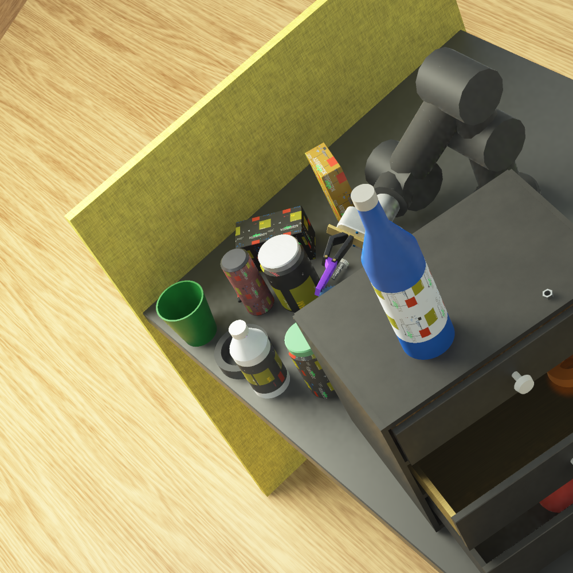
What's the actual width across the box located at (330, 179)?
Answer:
4 centimetres
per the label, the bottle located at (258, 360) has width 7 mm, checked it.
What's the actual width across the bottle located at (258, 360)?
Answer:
About 7 centimetres, going by the photo. Is 7 mm a typo?
